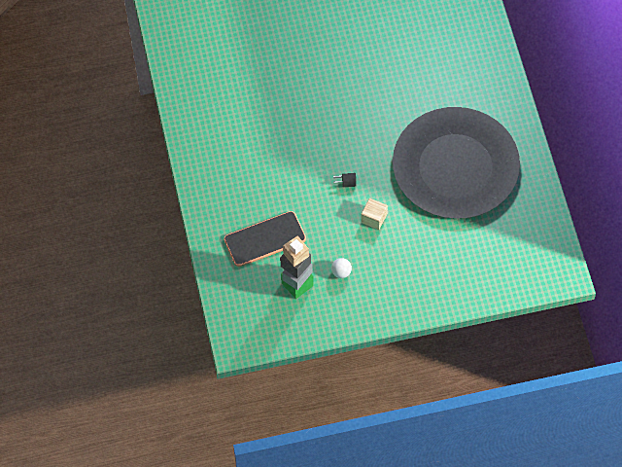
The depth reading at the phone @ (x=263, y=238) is 4.19 metres.
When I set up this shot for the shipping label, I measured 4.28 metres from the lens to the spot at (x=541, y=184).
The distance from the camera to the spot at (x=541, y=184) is 4.28 metres.
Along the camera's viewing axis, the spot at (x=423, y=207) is 4.23 metres out.
